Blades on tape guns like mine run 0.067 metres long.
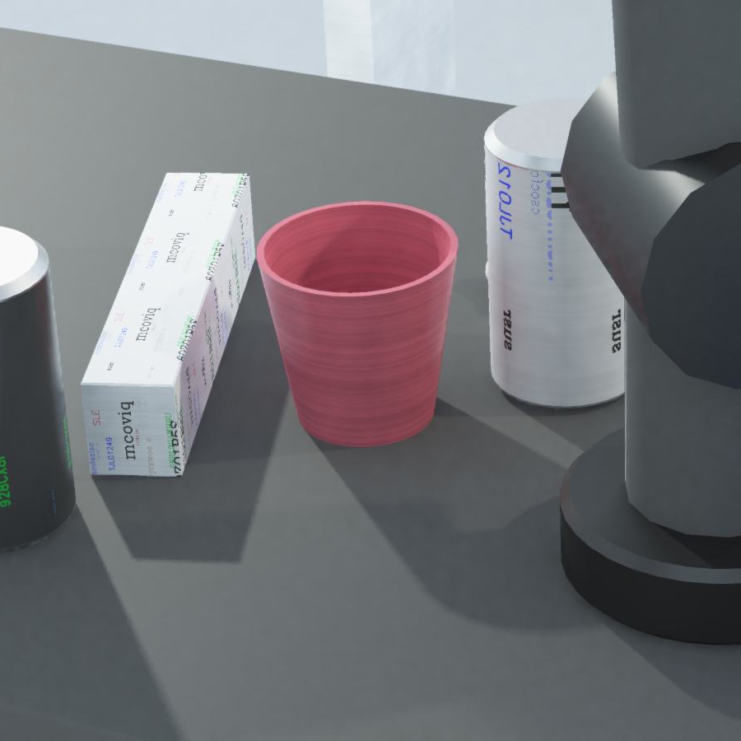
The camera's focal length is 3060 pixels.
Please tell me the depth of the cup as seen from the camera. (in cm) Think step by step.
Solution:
Actual size ≈ 7.5 cm
Opposite edges: (271, 310), (445, 335)
Apparent size = √((445 - 271)² + (335 - 310)²) = 176 px
Depth = focal length × actual size / apparent size = 3060 × 7.5 / 176 = 130.4 cm
